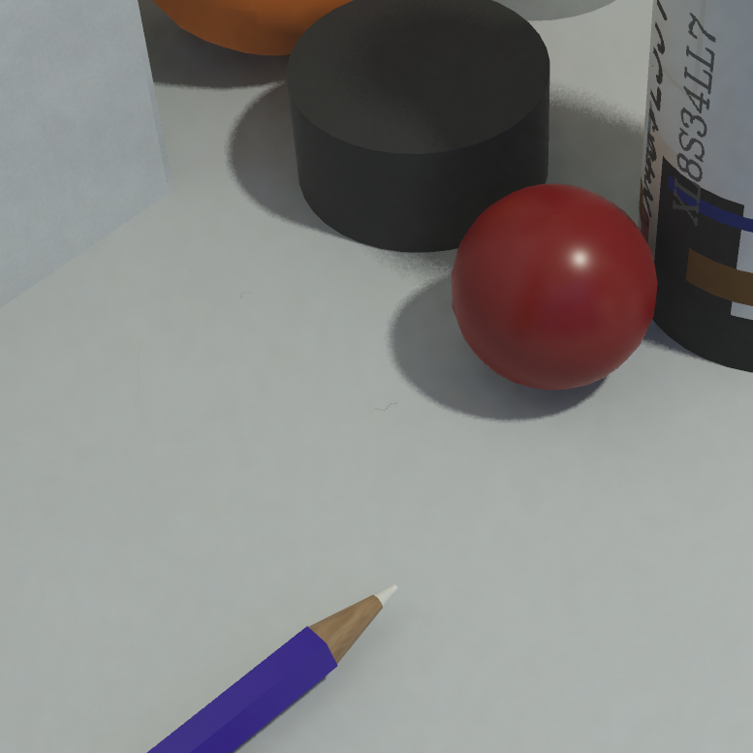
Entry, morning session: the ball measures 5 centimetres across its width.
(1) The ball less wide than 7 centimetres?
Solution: yes
